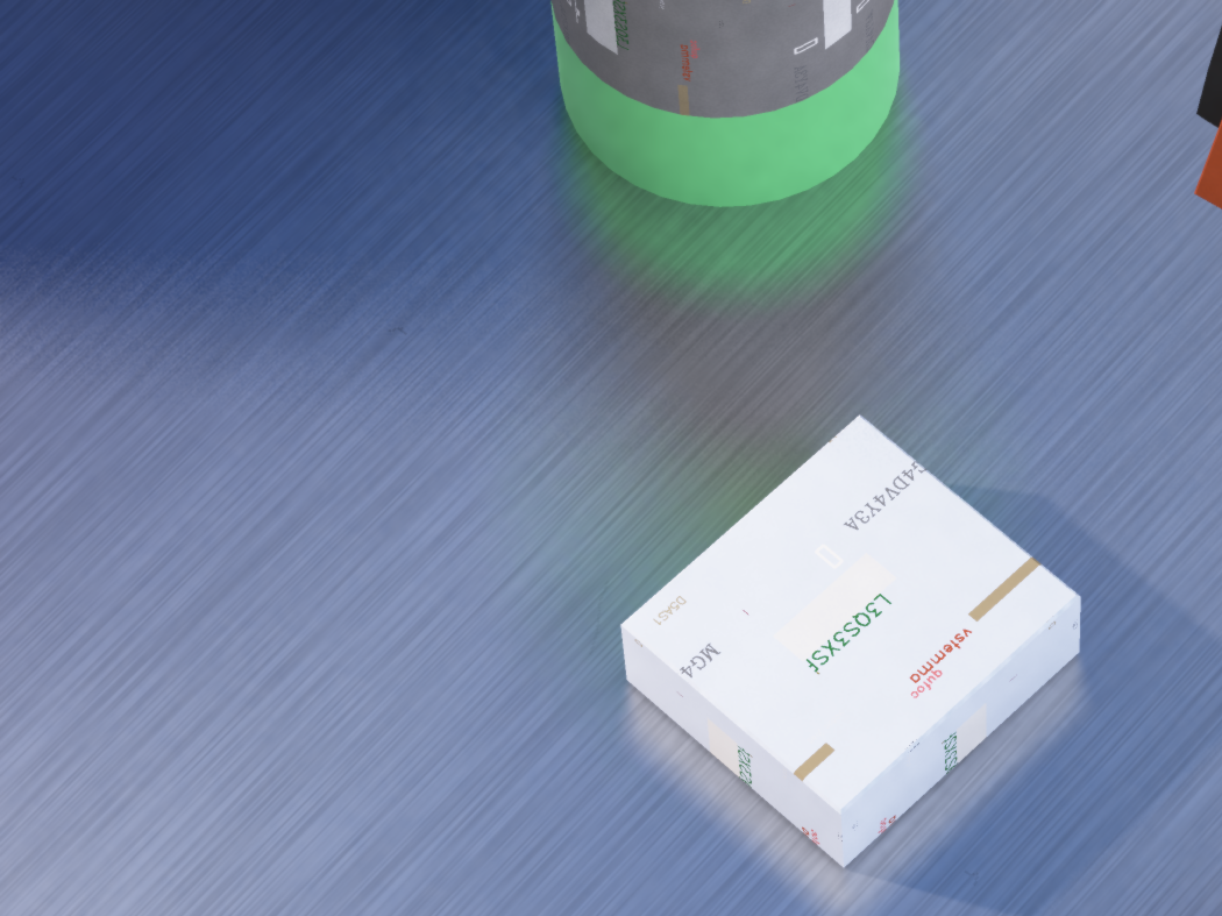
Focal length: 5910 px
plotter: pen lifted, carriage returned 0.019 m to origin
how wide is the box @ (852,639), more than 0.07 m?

Yes

